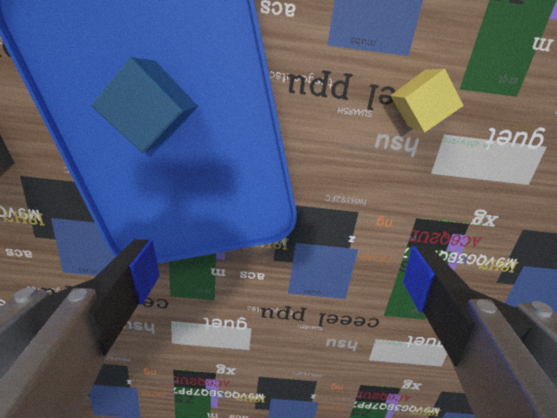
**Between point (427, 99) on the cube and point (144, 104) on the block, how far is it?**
0.199 metres

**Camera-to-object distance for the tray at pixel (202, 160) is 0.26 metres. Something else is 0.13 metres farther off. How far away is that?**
0.39 metres

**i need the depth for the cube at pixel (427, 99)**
0.213 metres

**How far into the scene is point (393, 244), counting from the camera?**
0.297 metres

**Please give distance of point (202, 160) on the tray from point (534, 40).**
0.278 metres

